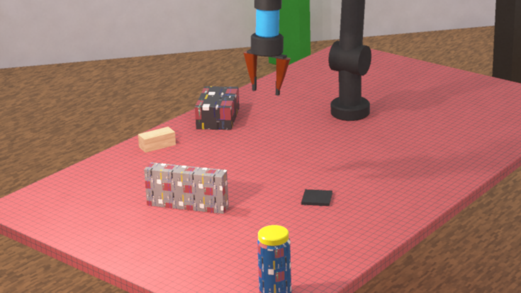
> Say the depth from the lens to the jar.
2.13 meters
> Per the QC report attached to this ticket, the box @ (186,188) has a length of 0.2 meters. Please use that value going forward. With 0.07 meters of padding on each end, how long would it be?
0.34 meters
